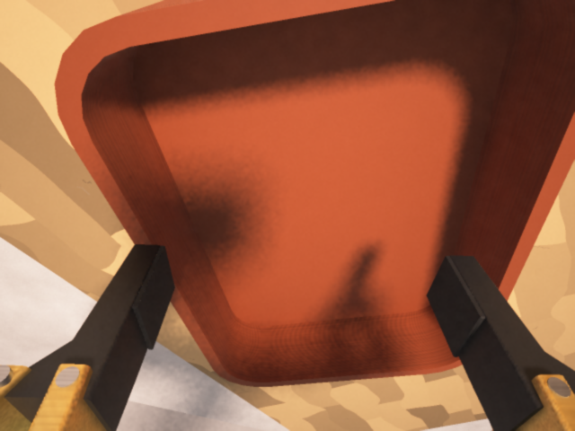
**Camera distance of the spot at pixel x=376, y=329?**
8.7 inches

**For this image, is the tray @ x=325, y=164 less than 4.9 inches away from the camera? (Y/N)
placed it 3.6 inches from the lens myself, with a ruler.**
Y

